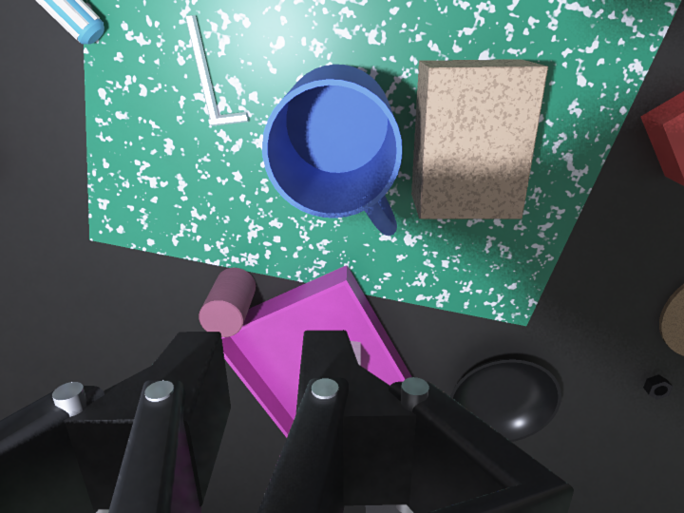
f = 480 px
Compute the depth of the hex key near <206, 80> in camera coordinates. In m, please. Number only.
0.334
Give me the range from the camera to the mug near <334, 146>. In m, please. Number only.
0.355
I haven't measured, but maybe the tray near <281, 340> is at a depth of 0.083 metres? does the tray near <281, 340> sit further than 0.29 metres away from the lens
yep
